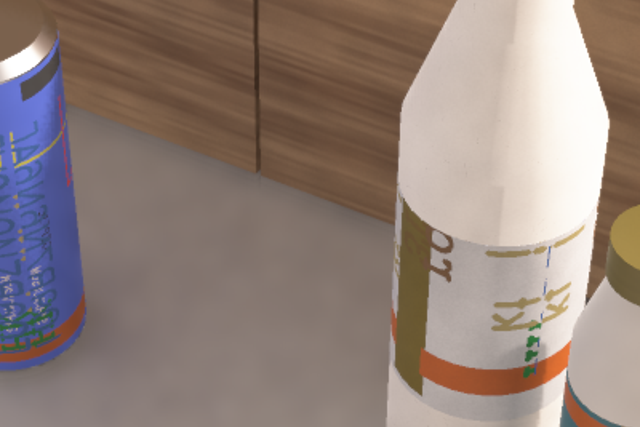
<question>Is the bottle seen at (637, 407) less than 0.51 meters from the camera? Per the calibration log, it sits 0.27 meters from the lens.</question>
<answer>yes</answer>
